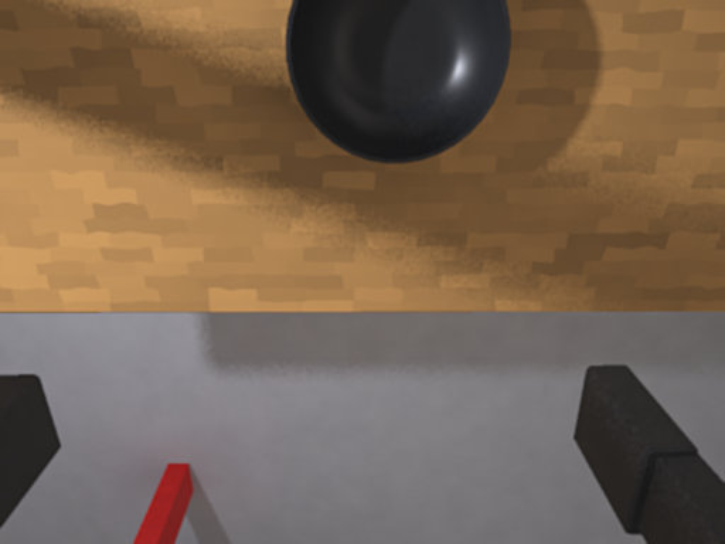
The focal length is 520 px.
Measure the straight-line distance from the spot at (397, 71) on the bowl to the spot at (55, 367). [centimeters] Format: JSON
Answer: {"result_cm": 142.7}
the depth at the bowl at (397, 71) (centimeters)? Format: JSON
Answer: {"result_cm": 35.3}
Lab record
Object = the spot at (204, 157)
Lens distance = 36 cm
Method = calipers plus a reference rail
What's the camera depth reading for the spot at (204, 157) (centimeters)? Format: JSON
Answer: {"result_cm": 36}
